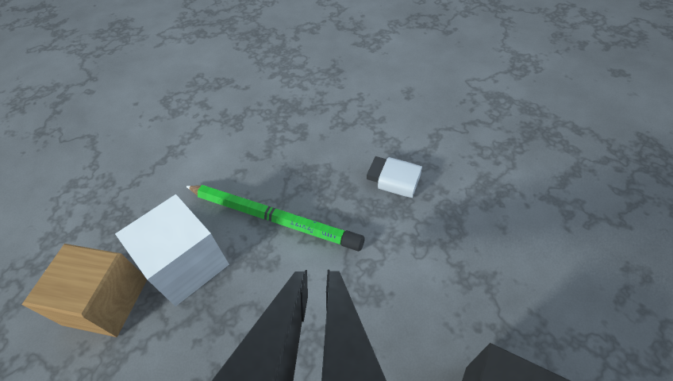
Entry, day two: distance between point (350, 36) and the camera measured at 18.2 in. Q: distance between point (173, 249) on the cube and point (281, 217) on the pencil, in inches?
3.2 in
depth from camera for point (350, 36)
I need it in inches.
18.2 in
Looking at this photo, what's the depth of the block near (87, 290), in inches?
9.2 in
